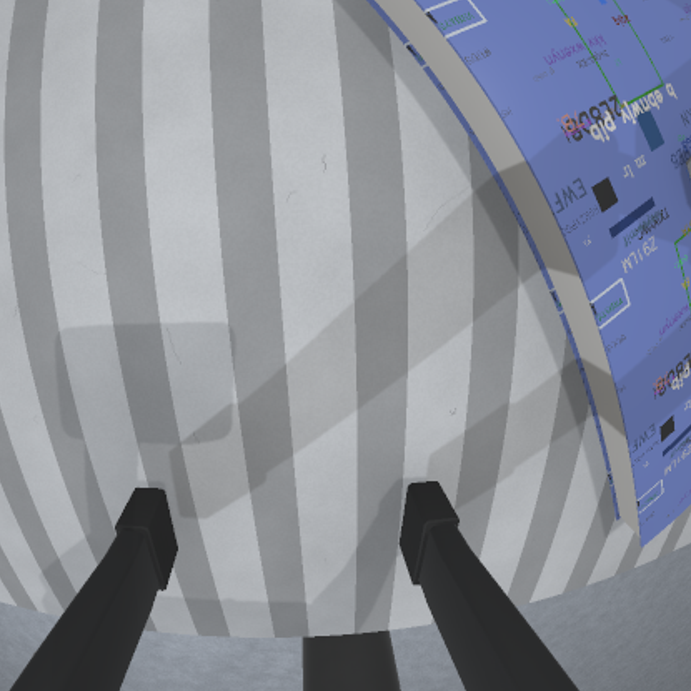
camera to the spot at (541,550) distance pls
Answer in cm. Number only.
13.8
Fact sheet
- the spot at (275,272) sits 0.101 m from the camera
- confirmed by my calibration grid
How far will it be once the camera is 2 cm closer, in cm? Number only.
8.1
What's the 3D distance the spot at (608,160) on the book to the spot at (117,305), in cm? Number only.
13.3
